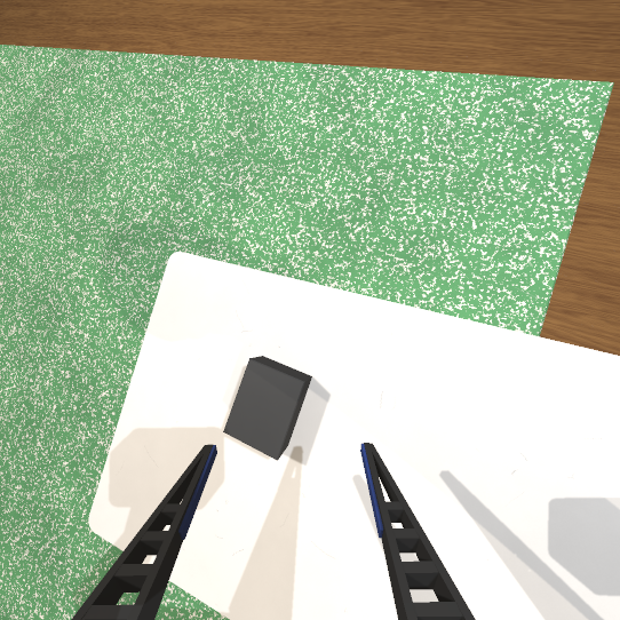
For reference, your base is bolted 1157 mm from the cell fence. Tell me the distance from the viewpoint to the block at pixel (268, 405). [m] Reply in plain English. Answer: Approximately 0.174 meters.
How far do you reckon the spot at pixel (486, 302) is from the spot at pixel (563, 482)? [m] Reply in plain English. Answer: They're about 0.119 meters apart.
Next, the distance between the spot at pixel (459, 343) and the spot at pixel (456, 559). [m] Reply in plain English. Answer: roughly 0.14 meters
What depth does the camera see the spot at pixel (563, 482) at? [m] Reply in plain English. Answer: It's about 0.154 meters away.
